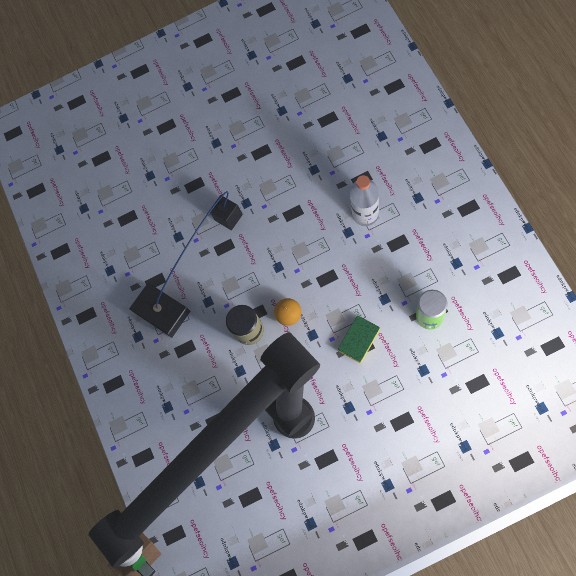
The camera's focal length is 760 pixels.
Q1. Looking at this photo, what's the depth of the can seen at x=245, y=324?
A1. Roughly 1.76m.

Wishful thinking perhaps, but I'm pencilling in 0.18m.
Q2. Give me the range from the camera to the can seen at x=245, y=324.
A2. Roughly 1.76m.

